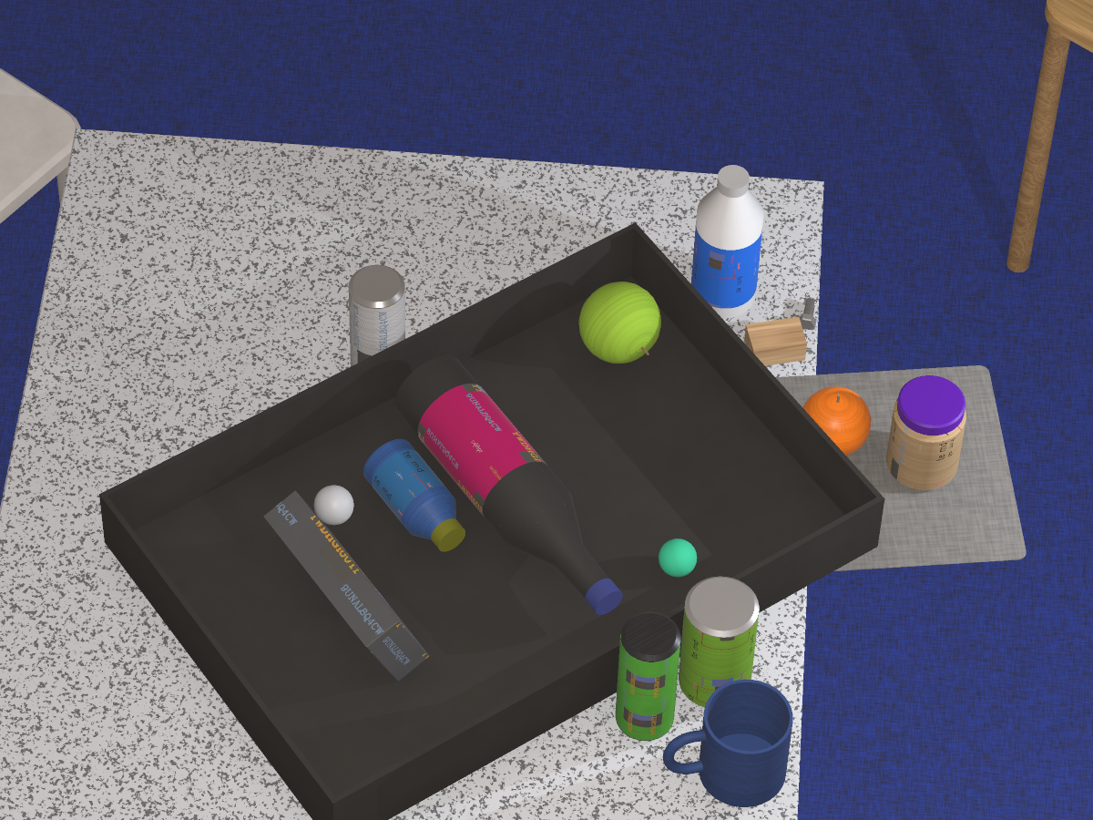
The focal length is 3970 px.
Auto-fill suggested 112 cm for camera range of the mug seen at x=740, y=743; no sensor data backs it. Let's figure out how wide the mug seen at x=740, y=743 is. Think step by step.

Distance ≈ 351.0 cm
Opposite edges: (703, 717), (786, 768)
Size in the image = sqrt((786 - 703)^2 + (768 - 717)^2) = 97 px
Real size = distance * size in the image / focal length = 351.0 * 97 / 3970 = 8.6 cm
